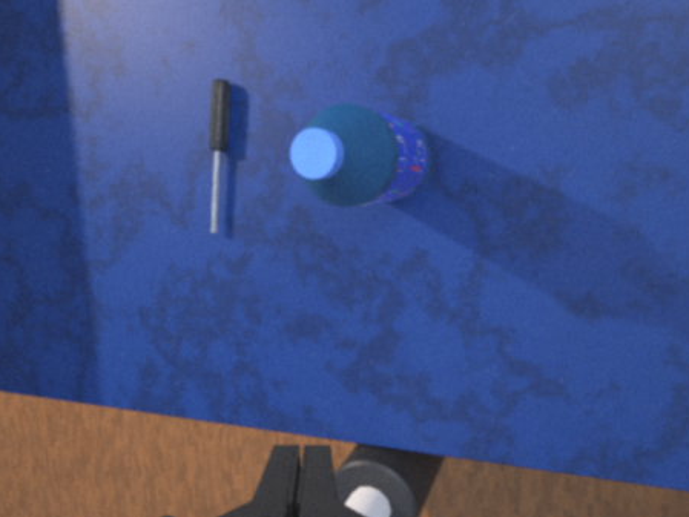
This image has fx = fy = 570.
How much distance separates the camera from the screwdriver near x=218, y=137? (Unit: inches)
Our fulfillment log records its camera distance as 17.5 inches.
The depth is 17.5 inches.
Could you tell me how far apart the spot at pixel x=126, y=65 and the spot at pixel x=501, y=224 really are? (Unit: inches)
It comes to 13.2 inches.
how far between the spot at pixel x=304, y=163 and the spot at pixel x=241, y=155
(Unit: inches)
It comes to 7.3 inches.
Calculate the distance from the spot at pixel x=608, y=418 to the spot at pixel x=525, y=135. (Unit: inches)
Straight line: 7.8 inches.
